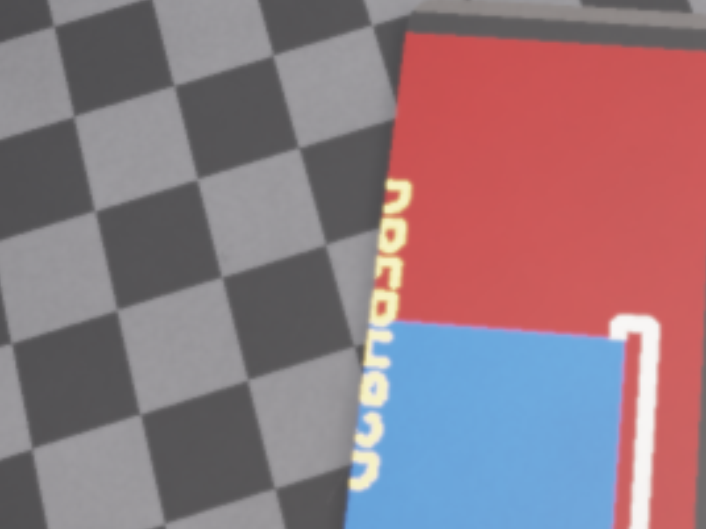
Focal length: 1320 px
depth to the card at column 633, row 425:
12.8 cm
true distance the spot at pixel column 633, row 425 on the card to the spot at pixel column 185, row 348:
4.6 cm
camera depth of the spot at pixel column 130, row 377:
13.9 cm
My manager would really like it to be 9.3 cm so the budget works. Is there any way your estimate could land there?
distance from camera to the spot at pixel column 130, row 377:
13.9 cm
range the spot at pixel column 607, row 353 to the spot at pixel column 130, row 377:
4.8 cm
